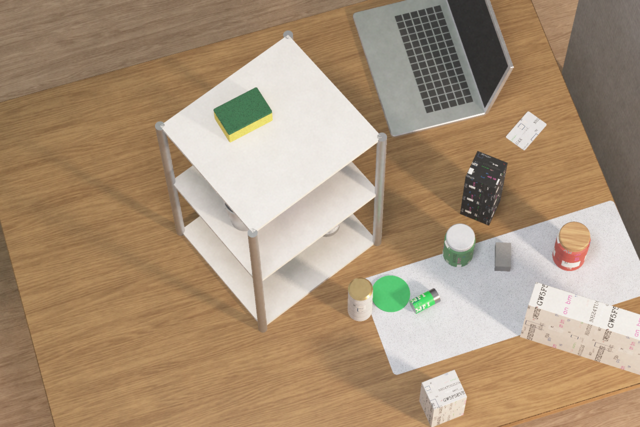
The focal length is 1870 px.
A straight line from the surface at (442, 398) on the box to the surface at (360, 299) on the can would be 28 centimetres long.
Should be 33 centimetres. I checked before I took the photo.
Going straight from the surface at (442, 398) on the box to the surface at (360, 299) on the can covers 33 centimetres.
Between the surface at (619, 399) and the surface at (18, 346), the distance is 185 centimetres.
